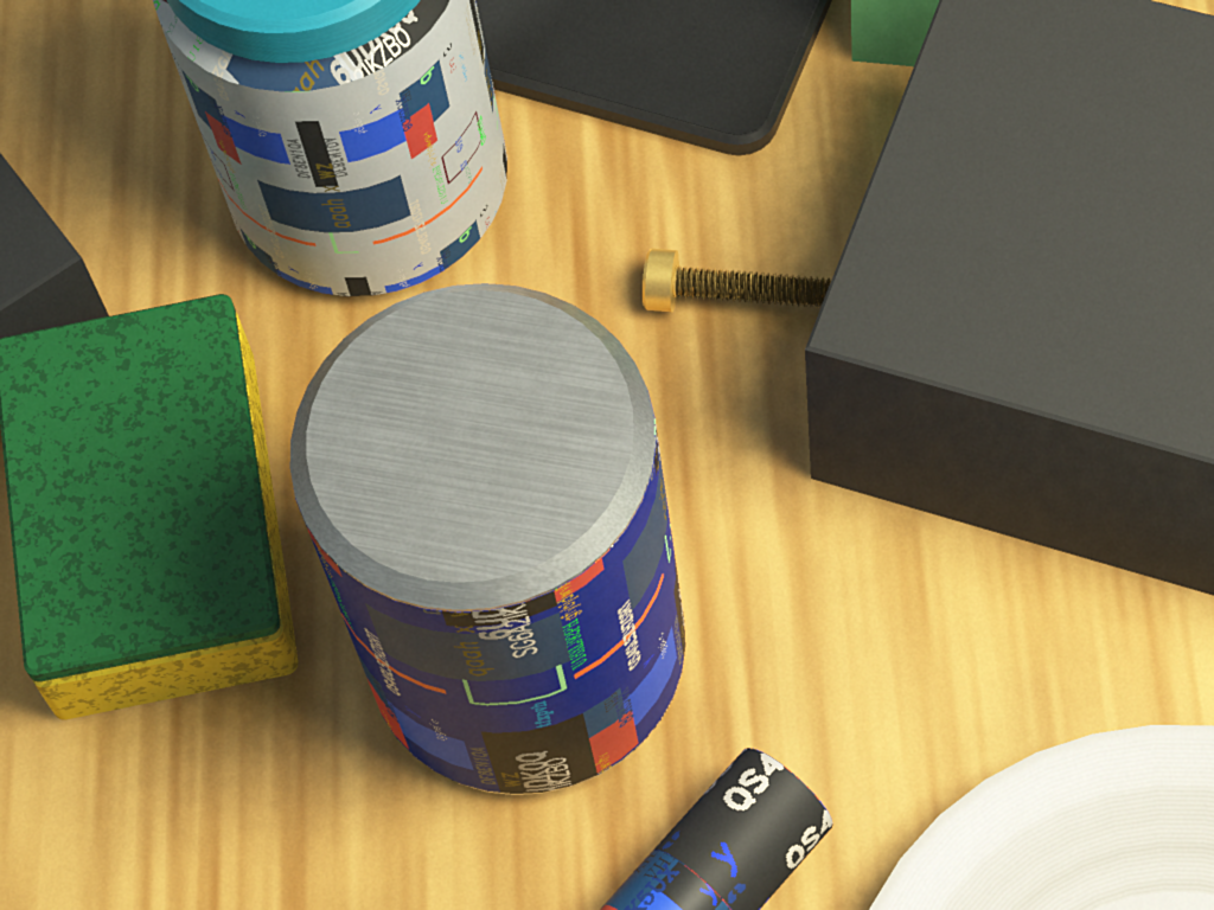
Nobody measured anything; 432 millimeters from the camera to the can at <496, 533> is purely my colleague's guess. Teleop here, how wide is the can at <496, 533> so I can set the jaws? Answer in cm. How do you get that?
Distance ≈ 59.3 cm
Opposite edges: (337, 603), (662, 474)
Span in pixels = √((662 − 337)² + (603 − 474)²) = 350 px
Focal length ≈ 2920 px
True span = distance × span in pixels ÷ focal length = 59.3 × 350 ÷ 2920 = 7.1 cm
